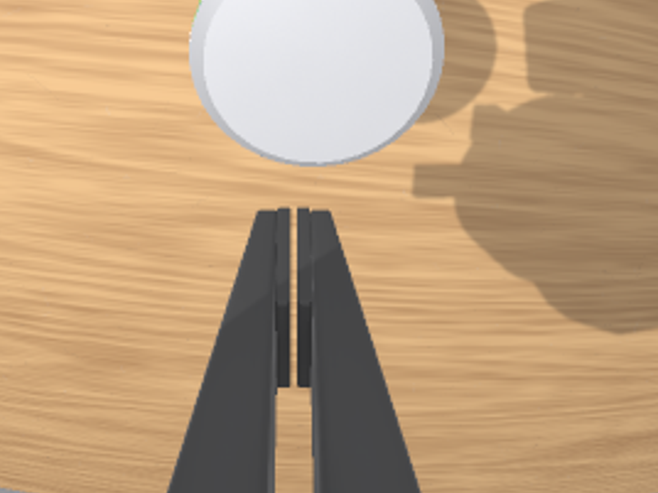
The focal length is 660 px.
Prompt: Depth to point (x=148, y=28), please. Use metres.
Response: 0.27 meters

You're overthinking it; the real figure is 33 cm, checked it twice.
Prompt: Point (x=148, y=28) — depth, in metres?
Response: 0.33 meters

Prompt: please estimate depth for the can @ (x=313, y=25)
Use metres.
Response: 0.186 meters

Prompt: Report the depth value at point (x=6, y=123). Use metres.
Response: 0.361 meters

